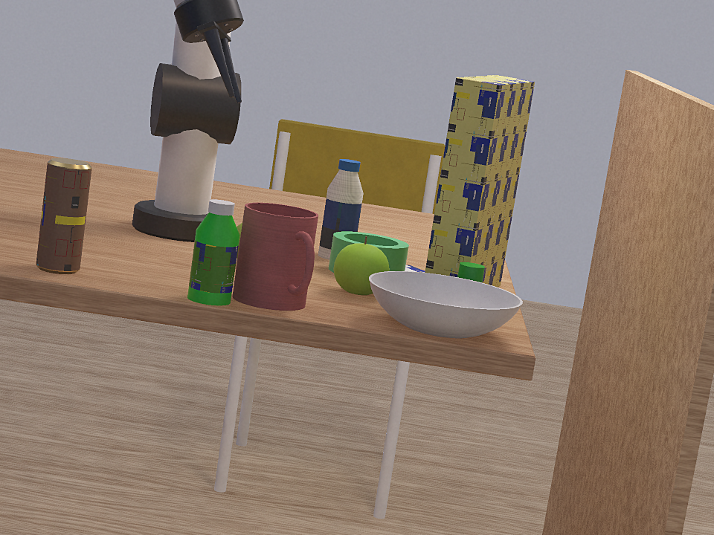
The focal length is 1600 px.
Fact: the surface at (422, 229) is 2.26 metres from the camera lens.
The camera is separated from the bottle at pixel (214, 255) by 1.58 metres.
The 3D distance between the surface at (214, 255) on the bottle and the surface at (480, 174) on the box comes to 0.33 metres.
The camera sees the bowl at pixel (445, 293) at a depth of 1.7 metres.
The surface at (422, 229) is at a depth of 2.26 metres.
